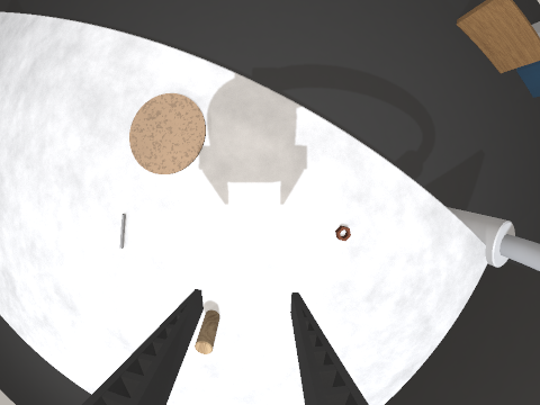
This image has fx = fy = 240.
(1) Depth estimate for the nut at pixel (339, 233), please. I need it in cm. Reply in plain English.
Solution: Maybe 27.3 centimeters.
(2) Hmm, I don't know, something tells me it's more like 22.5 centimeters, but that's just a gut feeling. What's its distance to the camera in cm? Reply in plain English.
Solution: About 27.3 centimeters from the camera.
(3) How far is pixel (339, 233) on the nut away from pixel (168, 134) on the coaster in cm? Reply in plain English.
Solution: I get 23.1 centimeters.
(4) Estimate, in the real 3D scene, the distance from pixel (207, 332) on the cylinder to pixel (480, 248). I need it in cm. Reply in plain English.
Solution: Around 45.5 centimeters.
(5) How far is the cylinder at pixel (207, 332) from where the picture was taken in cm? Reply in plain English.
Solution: Maybe 23.5 centimeters.
